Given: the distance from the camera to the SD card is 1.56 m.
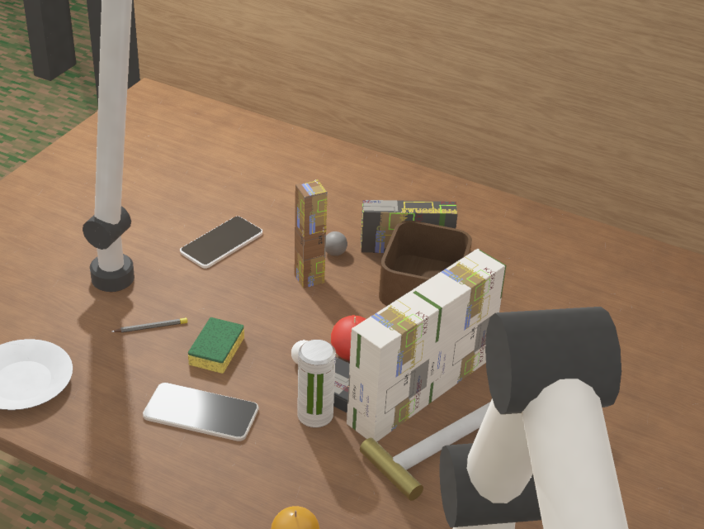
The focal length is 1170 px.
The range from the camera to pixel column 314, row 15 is 2.22 m.
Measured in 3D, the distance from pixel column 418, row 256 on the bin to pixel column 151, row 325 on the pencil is 0.49 m.
